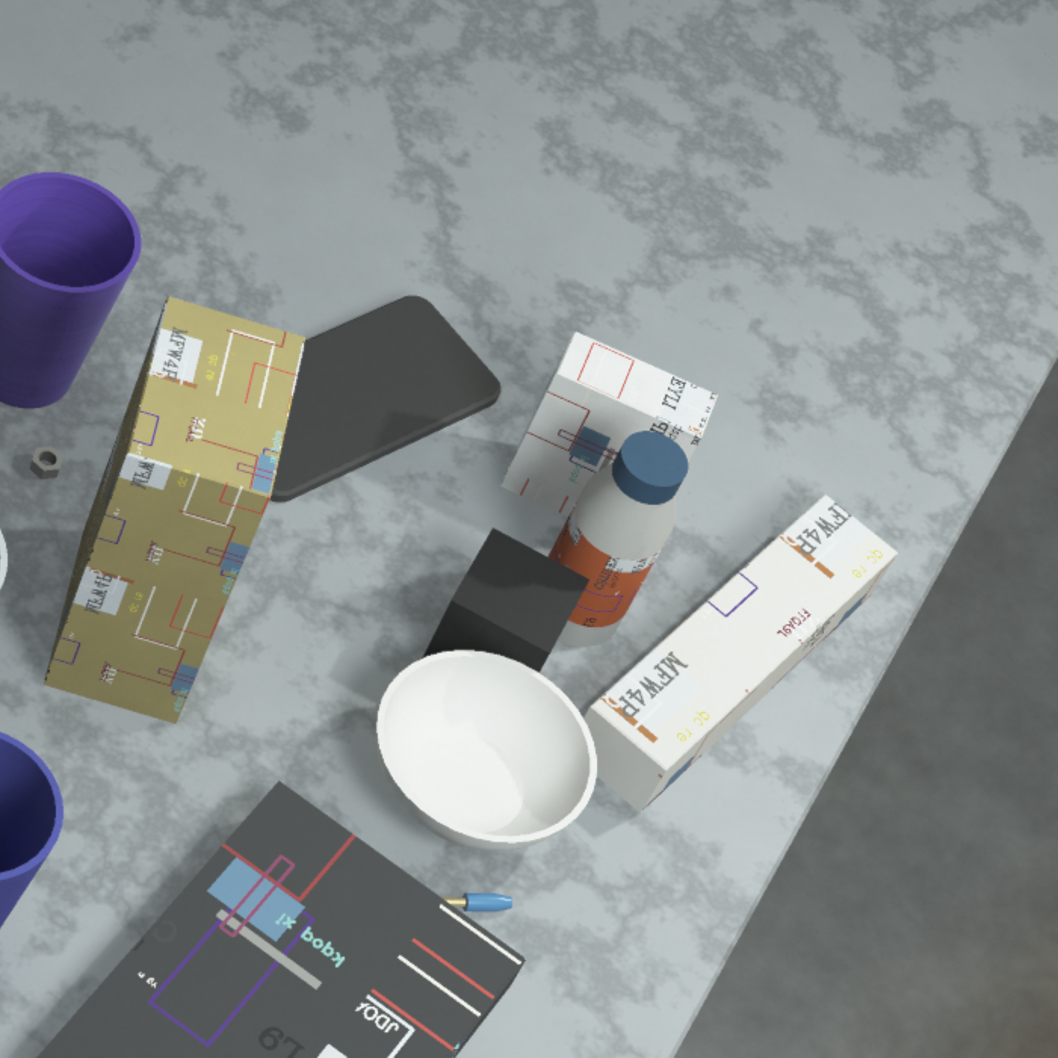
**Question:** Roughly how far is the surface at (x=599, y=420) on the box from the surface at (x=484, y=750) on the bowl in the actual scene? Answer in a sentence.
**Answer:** It's about 0.16 metres.

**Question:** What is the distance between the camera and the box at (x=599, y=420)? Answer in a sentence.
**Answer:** It's about 1.68 metres away.

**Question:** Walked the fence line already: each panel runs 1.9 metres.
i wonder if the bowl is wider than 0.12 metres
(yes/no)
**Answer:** No.

